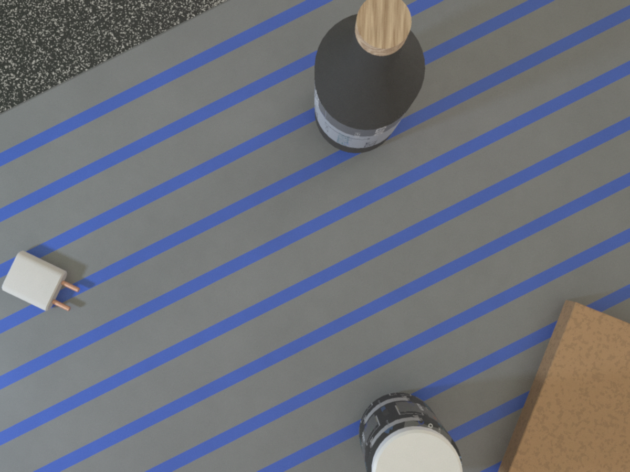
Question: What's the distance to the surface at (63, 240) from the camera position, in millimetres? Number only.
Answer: 745

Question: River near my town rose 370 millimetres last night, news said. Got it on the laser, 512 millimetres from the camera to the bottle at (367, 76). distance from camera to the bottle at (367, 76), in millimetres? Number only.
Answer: 512

